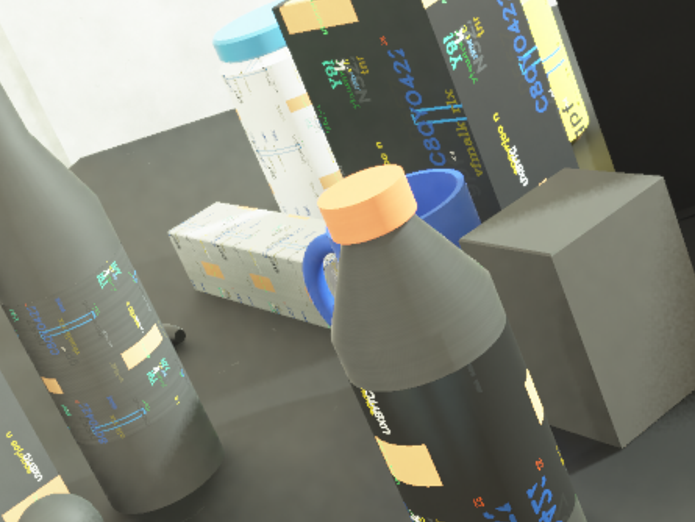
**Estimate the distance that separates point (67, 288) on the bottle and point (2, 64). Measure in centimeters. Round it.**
305 cm

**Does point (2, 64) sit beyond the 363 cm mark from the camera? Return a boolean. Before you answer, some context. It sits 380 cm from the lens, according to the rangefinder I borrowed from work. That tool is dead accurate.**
true

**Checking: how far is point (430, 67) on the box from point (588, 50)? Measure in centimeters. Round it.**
11 cm

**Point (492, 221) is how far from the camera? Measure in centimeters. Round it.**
59 cm

